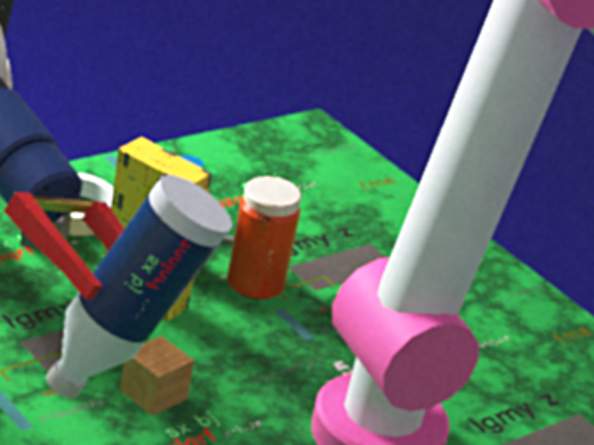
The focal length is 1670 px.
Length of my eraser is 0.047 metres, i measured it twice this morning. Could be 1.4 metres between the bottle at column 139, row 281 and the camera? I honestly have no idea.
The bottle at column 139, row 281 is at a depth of 1.3 metres.
